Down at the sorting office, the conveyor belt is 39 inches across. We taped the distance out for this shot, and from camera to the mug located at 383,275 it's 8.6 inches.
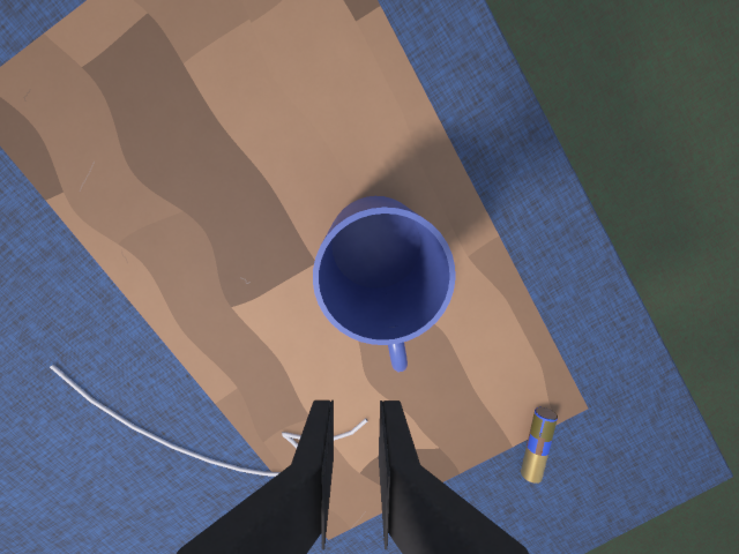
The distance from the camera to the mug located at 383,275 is 8.6 inches.
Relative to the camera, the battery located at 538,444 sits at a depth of 9.5 inches.
